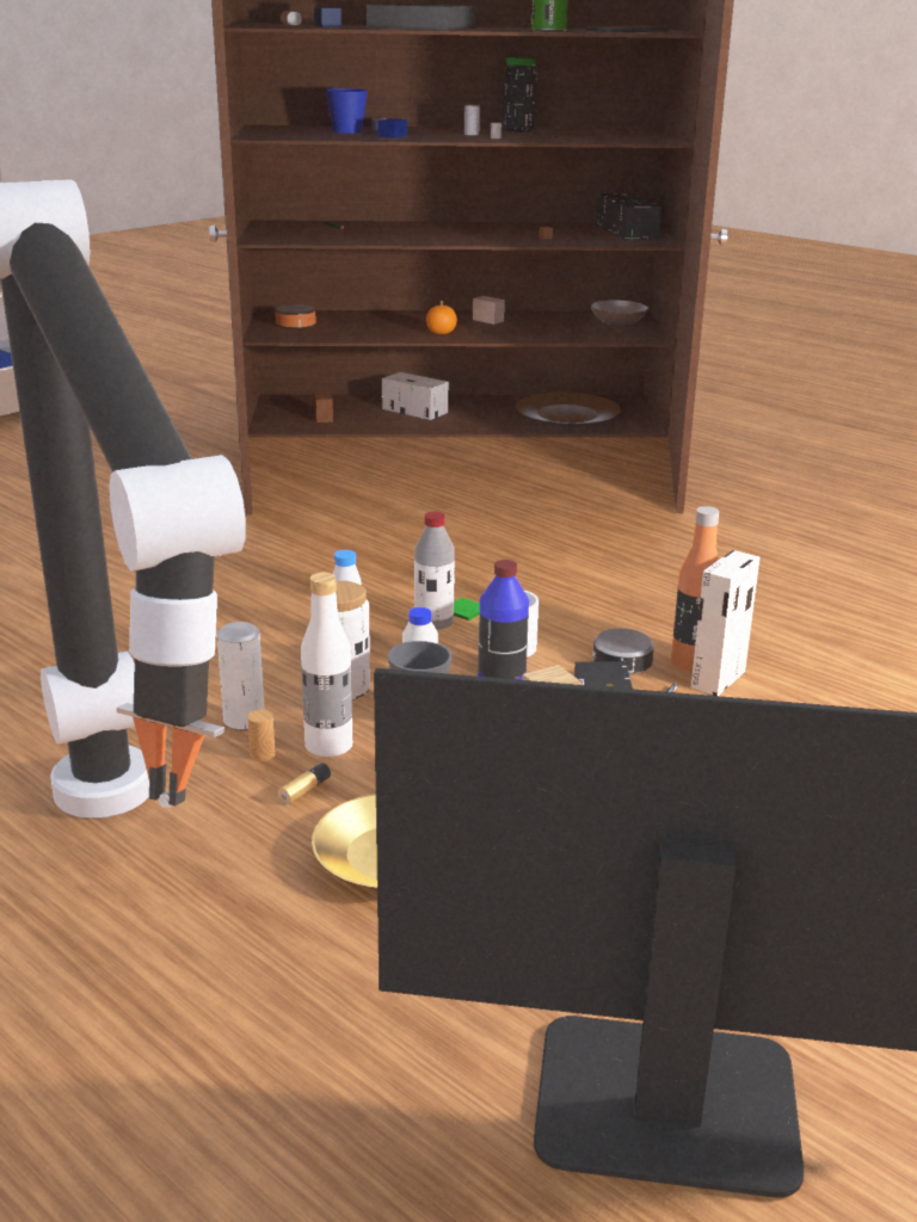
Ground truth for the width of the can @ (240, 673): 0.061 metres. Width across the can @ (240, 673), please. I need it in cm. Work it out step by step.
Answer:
Actual size = 6.1 cm (your figure)
No estimate is needed, so the answer is 6.1 cm.
